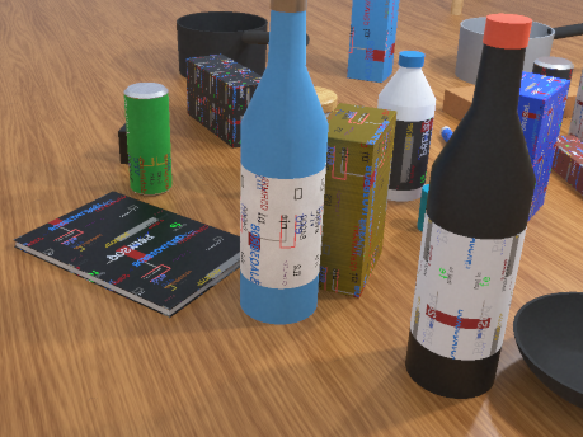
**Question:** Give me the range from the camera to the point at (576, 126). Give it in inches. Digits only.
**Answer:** 43.6

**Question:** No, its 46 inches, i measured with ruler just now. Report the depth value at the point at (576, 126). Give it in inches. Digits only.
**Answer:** 46

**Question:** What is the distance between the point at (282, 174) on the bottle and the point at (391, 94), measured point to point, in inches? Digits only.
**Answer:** 13

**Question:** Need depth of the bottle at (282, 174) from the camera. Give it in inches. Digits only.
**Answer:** 25.6

